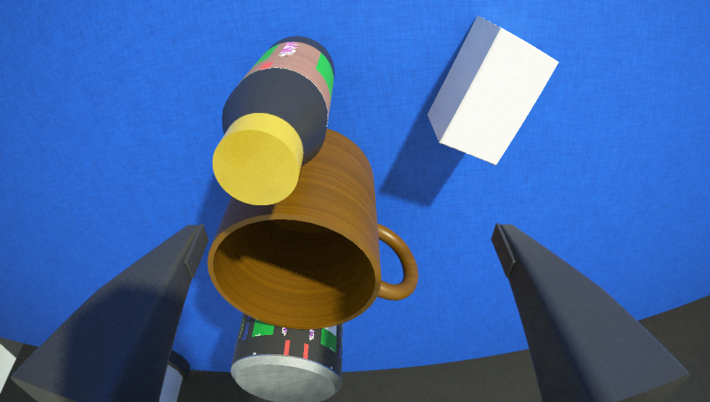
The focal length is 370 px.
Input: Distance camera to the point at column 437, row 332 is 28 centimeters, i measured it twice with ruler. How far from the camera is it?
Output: 28 centimeters
